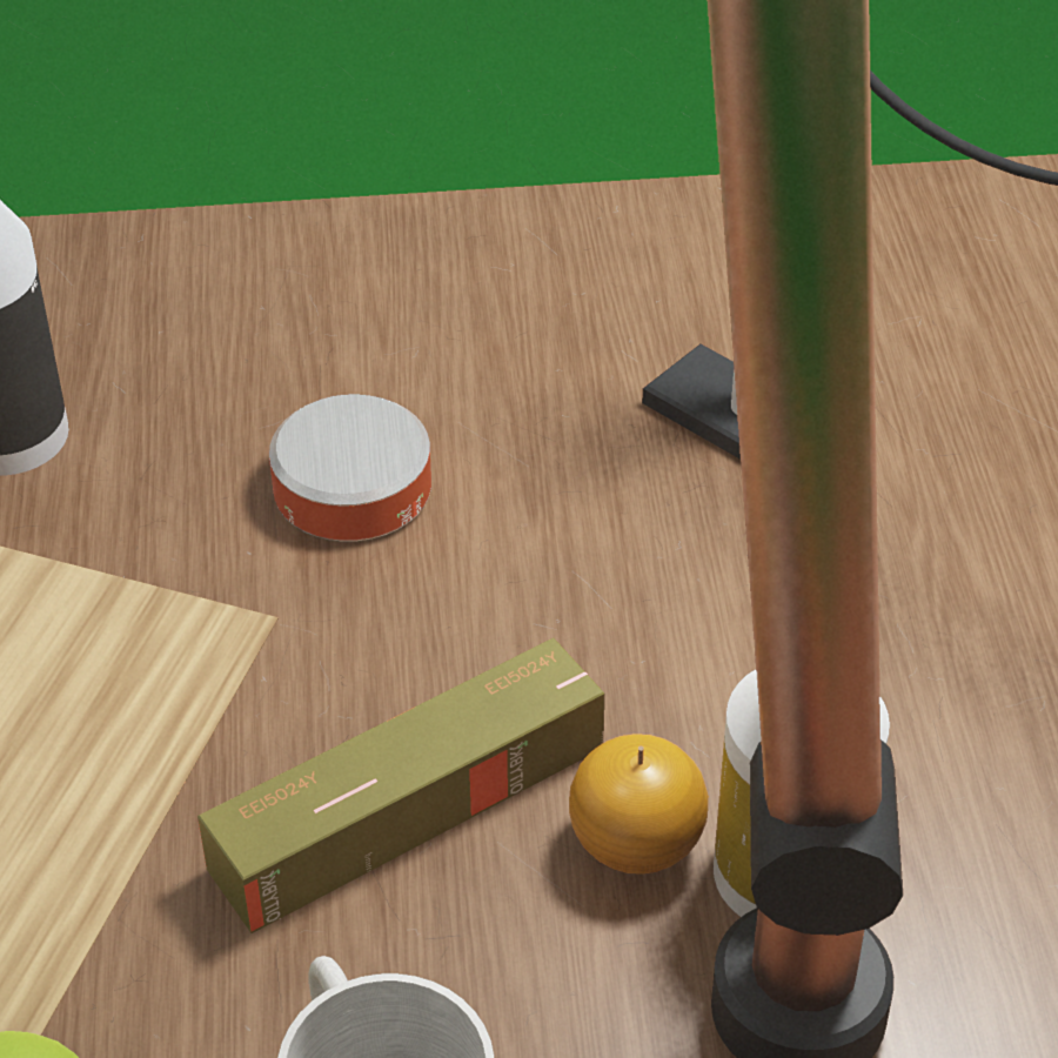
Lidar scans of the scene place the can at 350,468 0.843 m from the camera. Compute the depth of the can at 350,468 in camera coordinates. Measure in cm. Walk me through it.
Distance = 84.3 cm (your figure)
So the depth is 84.3 cm.
